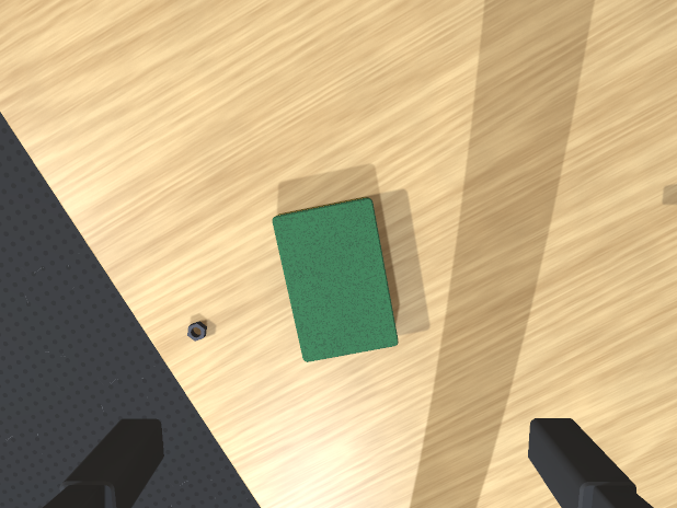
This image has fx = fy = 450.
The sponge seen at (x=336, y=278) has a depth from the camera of 32.3 centimetres.
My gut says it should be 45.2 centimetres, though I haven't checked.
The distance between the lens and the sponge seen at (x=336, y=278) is 32.3 centimetres.
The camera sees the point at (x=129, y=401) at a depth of 128.4 centimetres.
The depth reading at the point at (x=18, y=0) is 31.5 centimetres.
